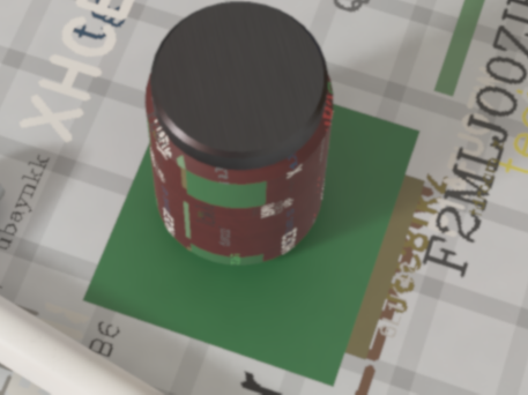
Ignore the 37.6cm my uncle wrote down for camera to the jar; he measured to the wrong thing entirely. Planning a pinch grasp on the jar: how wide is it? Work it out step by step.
Distance from the camera ≈ 62.6 cm
Opposite edges: (148, 133), (329, 133)
Apparent span = 329 − 148 = 181 px
Focal length ≈ 1550 px
True span = distance from the camera × apparent span ÷ focal length = 62.6 × 181 ÷ 1550 = 7.3 cm
